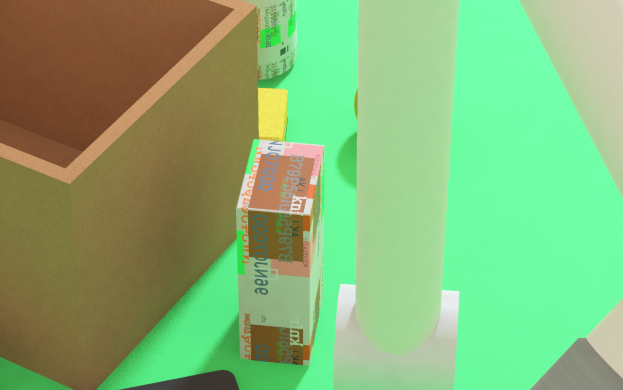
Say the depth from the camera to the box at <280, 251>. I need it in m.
About 1.6 metres.

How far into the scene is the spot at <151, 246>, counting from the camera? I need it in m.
Estimated at 1.66 metres.

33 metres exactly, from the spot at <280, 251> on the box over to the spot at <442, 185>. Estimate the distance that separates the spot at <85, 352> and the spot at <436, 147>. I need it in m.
~0.42 metres

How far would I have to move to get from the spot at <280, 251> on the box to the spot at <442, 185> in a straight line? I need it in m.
It looks closer to 0.27 metres, so I'd double-check that 33 metres.

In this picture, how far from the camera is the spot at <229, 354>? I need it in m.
1.68 metres, roughly.

